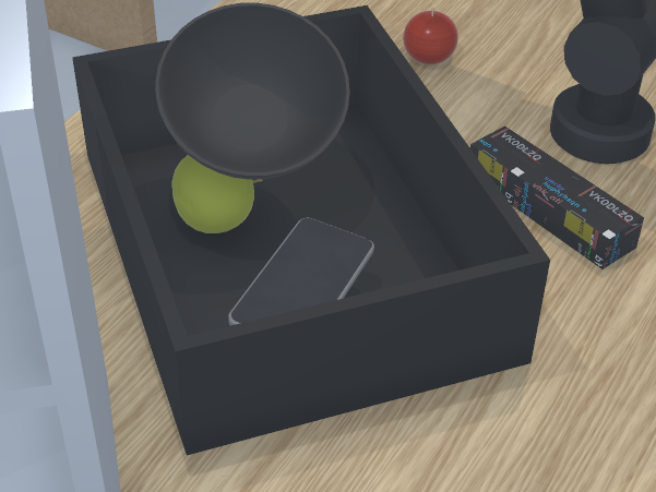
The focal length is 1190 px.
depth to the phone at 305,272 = 1.008 m
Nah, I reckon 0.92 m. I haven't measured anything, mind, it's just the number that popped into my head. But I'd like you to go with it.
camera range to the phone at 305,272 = 1.008 m
